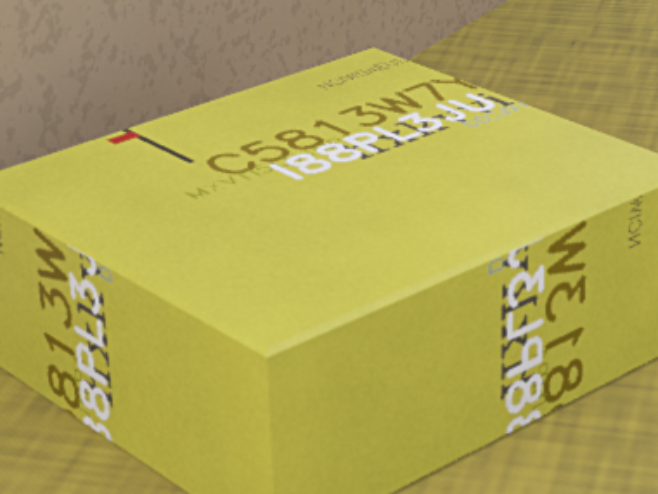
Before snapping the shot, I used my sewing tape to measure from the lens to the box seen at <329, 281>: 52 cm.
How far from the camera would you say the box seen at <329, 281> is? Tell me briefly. Depth: 52 cm.
